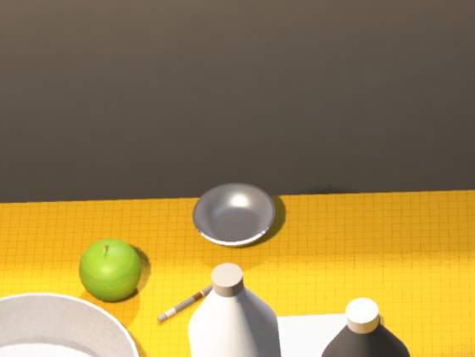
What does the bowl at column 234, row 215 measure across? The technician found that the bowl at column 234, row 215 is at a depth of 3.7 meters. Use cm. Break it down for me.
Depth = 370.0 cm (your figure)
Endpoints: (192, 215), (274, 215)
Apparent span = 274 - 192 = 82 px
Focal length: about 2730 px
True span = depth * apparent span / focal length = 370.0 * 82 / 2730 = 11.1 cm
